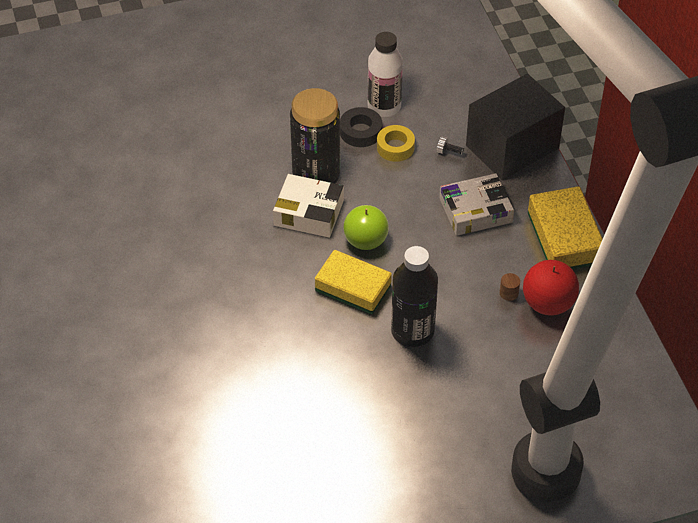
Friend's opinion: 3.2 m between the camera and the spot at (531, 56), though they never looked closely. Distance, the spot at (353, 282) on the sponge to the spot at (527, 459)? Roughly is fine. Taking depth into account, the spot at (353, 282) on the sponge and the spot at (527, 459) are 0.3 m apart.
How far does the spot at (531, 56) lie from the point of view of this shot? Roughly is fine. The z-distance from the camera to the spot at (531, 56) is 3.8 m.
